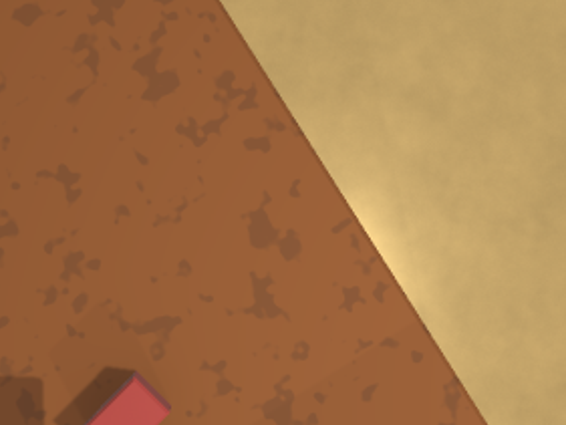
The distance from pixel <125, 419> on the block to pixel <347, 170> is 0.82 metres.
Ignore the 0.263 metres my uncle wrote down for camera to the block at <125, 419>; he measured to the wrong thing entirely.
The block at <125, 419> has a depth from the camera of 0.282 metres.
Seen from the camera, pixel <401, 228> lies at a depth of 1.086 metres.
